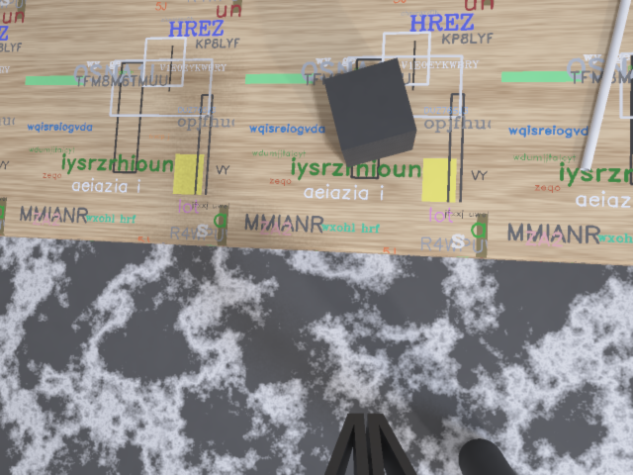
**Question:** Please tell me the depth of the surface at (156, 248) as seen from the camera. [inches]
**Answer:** 43.4 in

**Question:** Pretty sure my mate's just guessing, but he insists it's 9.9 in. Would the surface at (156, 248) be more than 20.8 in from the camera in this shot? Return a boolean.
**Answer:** true

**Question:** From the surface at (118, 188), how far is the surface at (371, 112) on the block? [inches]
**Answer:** 9 in

